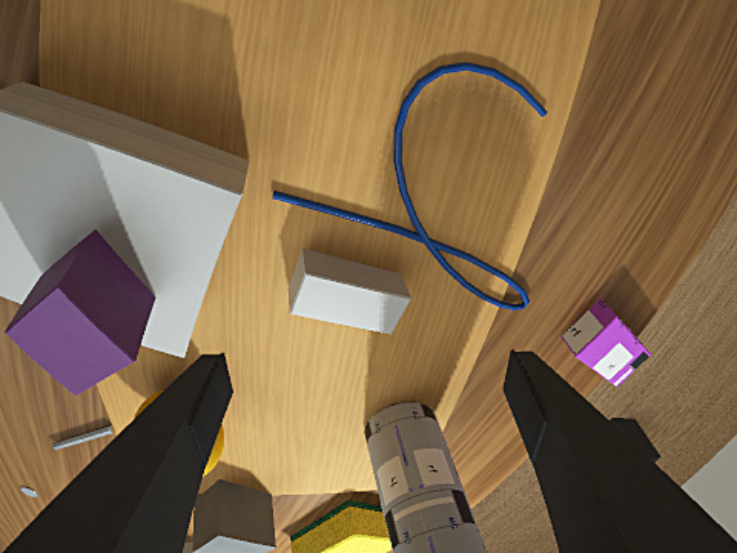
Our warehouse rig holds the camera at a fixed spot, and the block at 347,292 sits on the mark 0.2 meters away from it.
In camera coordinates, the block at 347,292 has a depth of 0.2 meters.
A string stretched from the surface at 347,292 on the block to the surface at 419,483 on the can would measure 0.127 meters.
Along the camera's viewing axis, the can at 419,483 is 0.233 meters out.
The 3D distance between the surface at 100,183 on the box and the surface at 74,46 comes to 0.068 meters.
